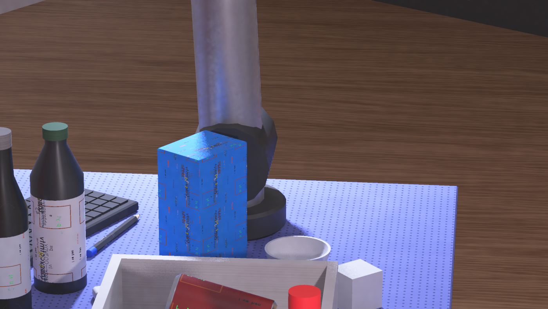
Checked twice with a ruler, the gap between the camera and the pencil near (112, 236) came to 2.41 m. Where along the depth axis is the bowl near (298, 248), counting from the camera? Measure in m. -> The bowl near (298, 248) has a depth from the camera of 2.36 m.
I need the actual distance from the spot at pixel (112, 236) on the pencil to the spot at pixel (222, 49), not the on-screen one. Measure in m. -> The spot at pixel (112, 236) on the pencil and the spot at pixel (222, 49) are 0.25 m apart.
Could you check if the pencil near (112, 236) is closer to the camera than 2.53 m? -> yes
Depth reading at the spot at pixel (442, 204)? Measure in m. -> The spot at pixel (442, 204) is at a depth of 2.53 m.
